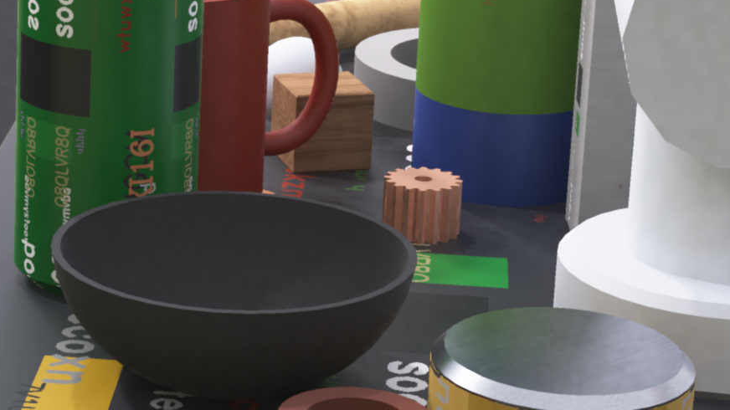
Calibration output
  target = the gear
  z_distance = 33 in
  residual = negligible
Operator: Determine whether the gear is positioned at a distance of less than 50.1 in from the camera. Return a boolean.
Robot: True
